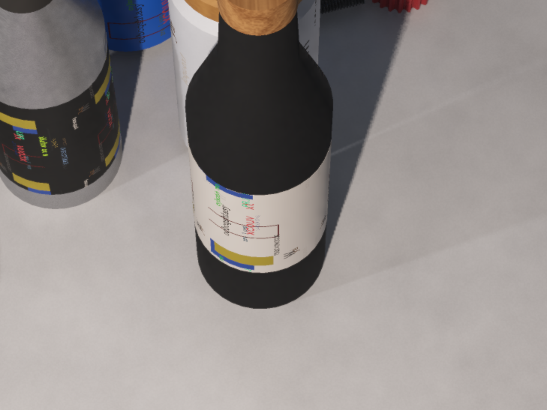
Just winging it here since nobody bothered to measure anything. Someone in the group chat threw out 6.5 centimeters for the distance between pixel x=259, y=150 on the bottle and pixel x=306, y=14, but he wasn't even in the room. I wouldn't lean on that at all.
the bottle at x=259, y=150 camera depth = 75.9 centimeters
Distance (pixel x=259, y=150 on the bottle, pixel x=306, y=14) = 8 centimeters
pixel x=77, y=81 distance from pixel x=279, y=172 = 10.6 centimeters
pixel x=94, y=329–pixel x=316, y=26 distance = 17.5 centimeters
